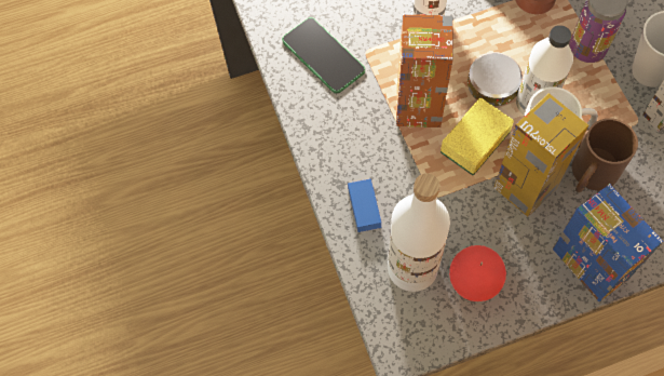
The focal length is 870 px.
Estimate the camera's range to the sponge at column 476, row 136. 133.4cm
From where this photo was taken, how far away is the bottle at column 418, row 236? 109.6cm
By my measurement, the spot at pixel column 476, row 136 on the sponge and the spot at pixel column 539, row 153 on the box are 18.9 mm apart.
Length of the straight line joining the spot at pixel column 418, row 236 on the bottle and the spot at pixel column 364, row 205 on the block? 22.9cm
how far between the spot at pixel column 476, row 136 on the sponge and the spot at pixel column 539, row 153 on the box That 18.9 mm doesn't fit this picture. I'd estimate 18.9cm.
